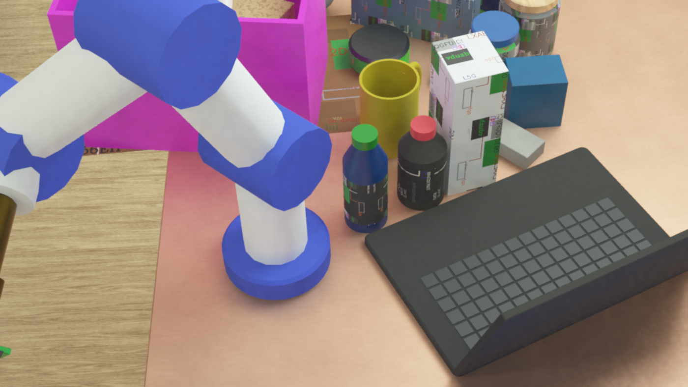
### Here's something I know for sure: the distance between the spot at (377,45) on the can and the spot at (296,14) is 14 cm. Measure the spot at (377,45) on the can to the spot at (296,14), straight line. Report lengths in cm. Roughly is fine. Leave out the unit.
14

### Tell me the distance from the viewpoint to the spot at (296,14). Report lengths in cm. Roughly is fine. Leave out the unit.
171

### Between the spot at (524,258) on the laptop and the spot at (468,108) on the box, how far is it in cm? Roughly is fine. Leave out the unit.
22

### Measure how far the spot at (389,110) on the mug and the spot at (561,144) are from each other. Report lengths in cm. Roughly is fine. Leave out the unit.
28

